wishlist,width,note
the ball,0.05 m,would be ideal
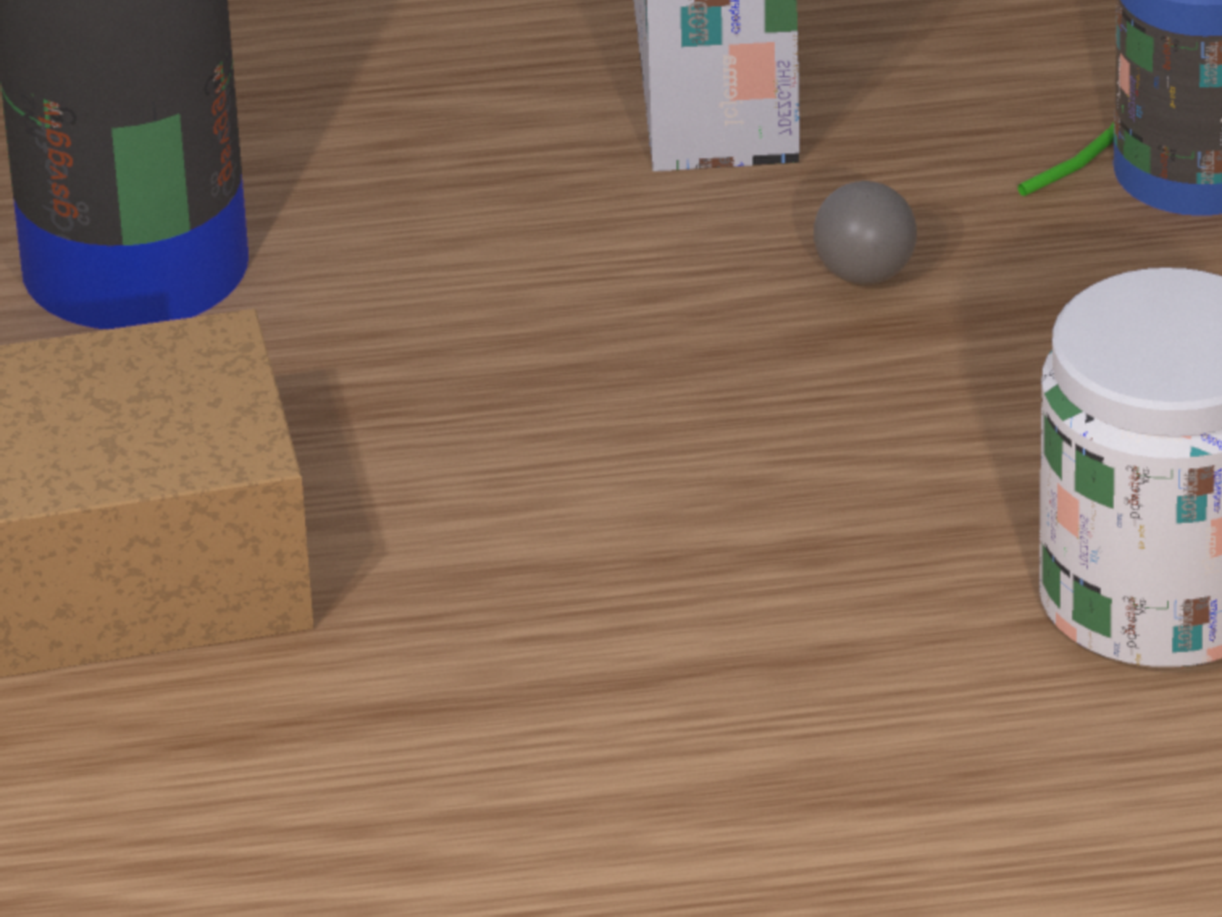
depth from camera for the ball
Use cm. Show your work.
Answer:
Actual span ~ 3.9 cm
Endpoints: (814, 232), (916, 232)
Apparent span = 916 - 814 = 102 px
Focal length ~ 6110 px
Distance from the camera = focal length * actual span / apparent span = 6110 * 3.9 / 102 = 233.6 cm
